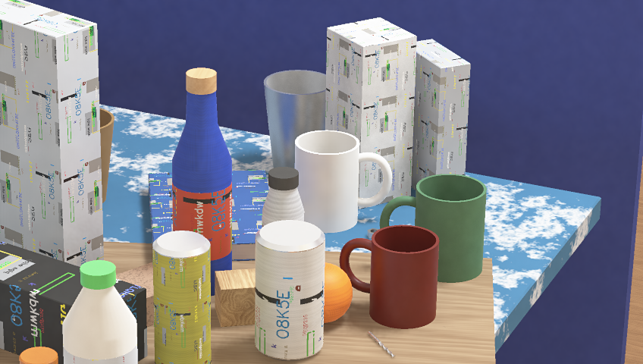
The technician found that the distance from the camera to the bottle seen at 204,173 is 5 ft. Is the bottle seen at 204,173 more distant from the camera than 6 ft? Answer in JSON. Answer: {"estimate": false}
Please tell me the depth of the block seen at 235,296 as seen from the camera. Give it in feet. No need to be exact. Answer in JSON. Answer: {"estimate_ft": 5}
